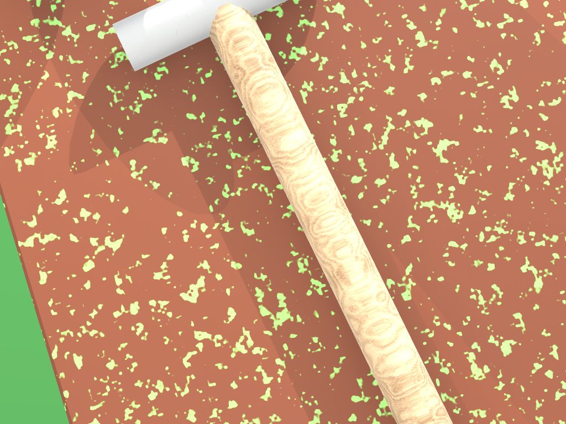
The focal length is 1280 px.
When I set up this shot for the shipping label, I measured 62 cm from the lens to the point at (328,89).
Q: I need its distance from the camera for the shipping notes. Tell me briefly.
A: The point at (328,89) has a depth from the camera of 62 cm.
